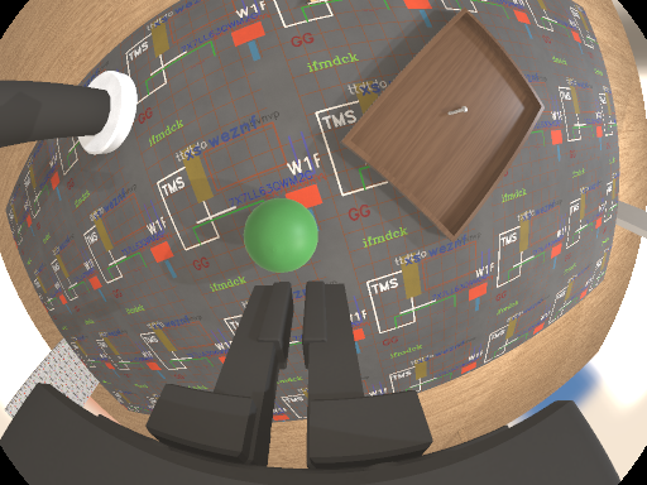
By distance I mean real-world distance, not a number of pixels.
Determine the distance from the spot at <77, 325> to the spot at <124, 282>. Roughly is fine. ~10 inches.
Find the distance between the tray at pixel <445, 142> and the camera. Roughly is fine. ~7 inches.
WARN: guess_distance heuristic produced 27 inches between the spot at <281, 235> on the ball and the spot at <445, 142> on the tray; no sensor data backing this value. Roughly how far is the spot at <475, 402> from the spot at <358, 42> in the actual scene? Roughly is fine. ~113 inches.
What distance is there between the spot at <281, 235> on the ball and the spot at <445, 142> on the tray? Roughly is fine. ~6 inches.
